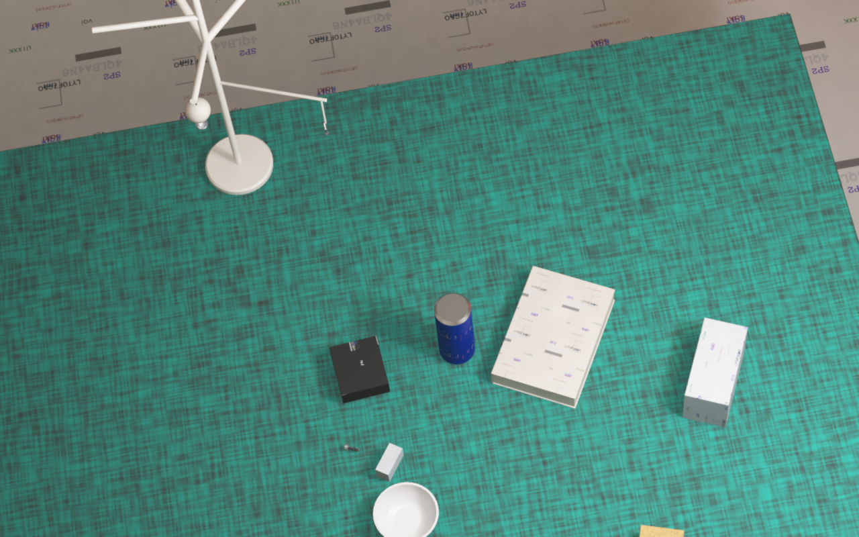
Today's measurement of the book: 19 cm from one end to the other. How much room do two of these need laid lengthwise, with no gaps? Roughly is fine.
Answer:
38 cm
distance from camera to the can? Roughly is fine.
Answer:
310 cm
